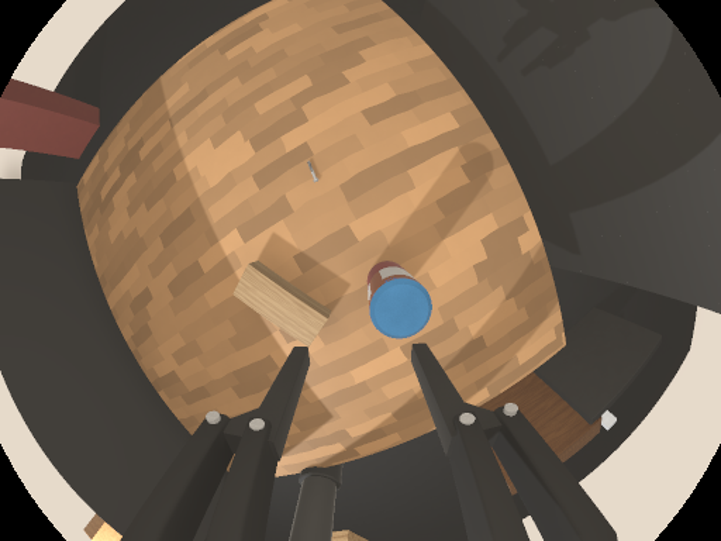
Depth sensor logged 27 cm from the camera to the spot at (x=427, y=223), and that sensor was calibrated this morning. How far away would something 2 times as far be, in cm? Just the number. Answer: 54
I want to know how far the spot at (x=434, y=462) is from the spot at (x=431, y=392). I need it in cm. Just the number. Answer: 162.4
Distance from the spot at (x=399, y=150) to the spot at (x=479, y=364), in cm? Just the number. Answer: 29.3
